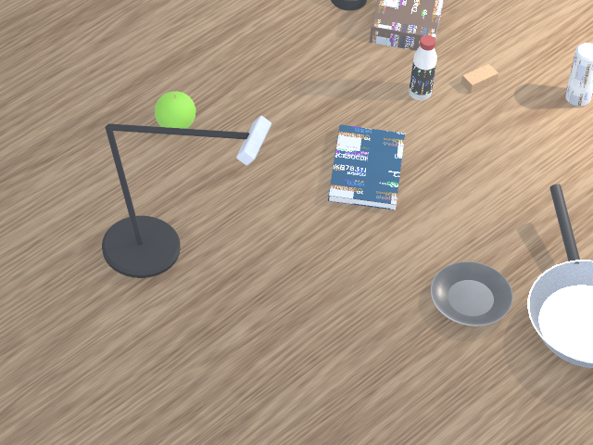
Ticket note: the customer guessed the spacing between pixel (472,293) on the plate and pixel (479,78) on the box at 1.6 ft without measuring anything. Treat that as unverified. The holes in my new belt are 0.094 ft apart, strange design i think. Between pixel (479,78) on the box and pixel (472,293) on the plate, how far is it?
1.8 ft.
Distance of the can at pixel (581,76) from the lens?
12.3 ft.
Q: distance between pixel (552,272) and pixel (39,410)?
3.2 ft.
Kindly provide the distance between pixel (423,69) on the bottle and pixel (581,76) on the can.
1 ft.
